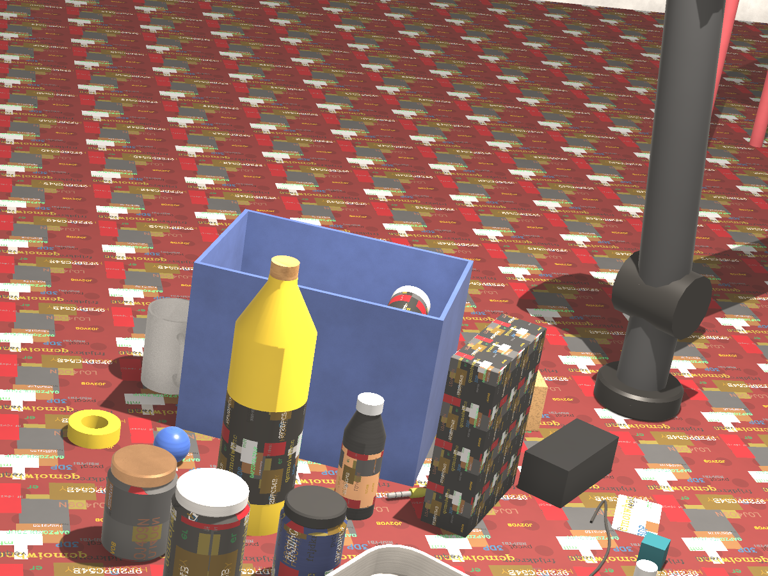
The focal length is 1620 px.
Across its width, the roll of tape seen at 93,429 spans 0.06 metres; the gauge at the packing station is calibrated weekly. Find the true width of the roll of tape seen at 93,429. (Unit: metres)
0.06

